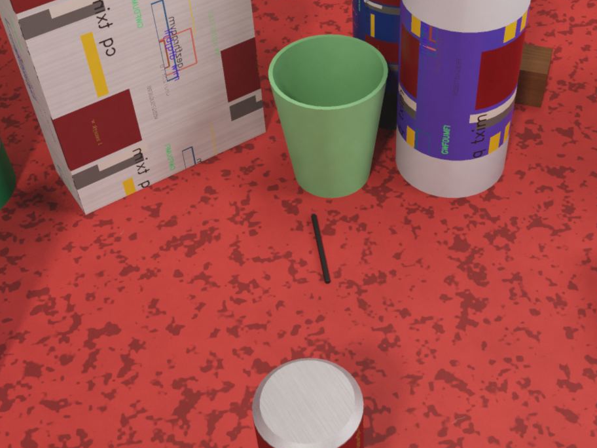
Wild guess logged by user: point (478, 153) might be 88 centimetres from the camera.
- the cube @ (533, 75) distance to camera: 73.2 centimetres
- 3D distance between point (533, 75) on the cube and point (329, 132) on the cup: 20.8 centimetres
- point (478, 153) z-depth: 65.6 centimetres
